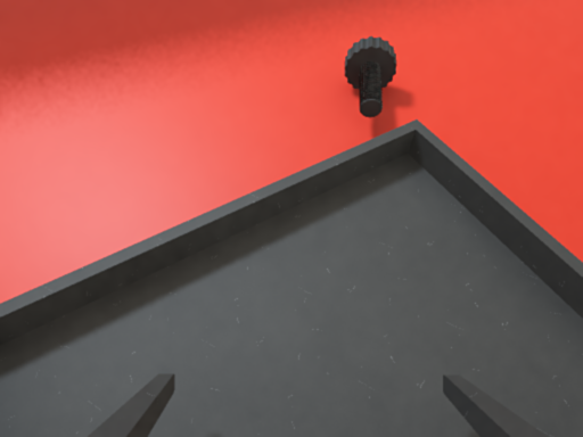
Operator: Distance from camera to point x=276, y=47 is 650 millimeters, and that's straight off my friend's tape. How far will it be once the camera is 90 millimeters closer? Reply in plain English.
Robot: That would be 560 millimeters.
